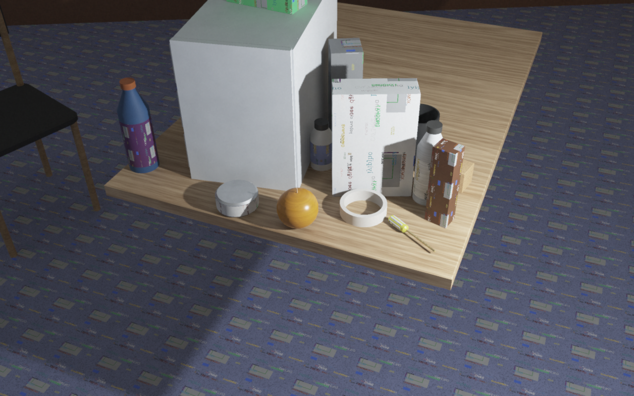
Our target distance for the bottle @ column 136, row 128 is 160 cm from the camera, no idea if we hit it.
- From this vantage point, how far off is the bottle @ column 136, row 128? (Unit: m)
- About 1.35 meters
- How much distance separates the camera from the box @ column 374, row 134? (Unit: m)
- About 1.25 meters
